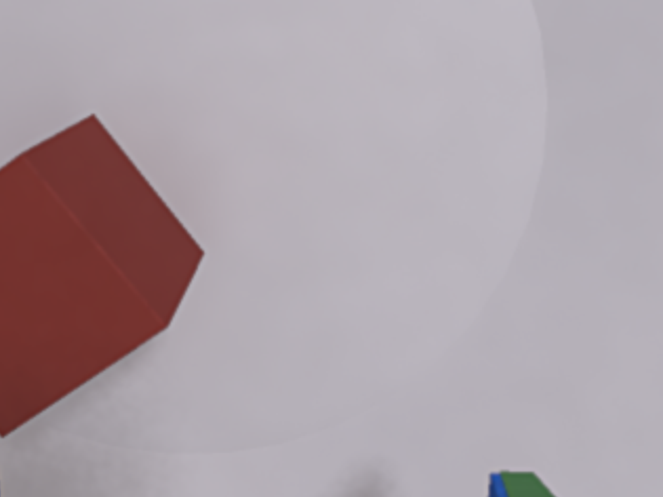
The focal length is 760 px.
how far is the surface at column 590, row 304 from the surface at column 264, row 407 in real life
About 6.4 cm, straight-line.
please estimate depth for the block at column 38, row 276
It's 10.7 cm away.
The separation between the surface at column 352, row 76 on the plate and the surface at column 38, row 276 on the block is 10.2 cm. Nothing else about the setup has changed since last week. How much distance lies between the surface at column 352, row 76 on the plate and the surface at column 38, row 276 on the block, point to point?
It comes to 10.2 cm.
